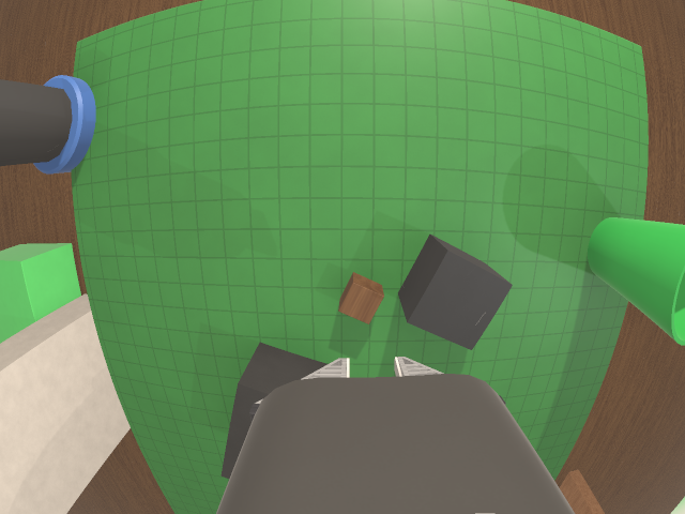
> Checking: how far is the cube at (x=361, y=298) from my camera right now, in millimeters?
221
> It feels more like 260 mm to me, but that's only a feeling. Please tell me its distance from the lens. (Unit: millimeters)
221
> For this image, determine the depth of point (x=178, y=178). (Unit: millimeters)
228
